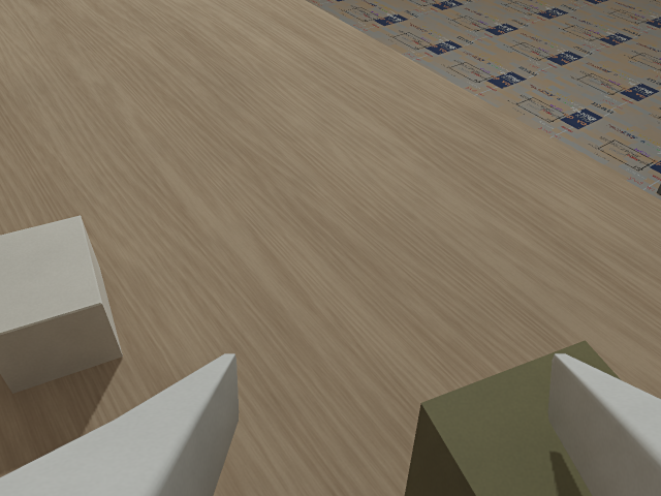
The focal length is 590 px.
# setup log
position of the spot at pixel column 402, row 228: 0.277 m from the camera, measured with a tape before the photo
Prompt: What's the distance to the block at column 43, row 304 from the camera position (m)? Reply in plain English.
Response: The range from the camera to the block at column 43, row 304 is 0.203 m.

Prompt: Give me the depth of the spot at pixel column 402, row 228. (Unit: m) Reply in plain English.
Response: The distance from the camera to the spot at pixel column 402, row 228 is 0.277 m.

